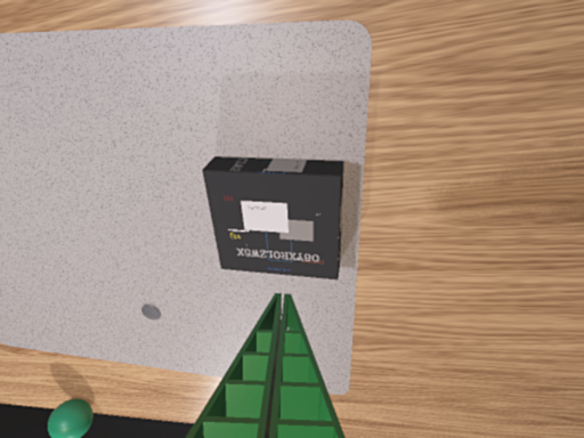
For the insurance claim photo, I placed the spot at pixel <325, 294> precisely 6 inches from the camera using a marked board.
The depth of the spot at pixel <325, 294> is 6 inches.
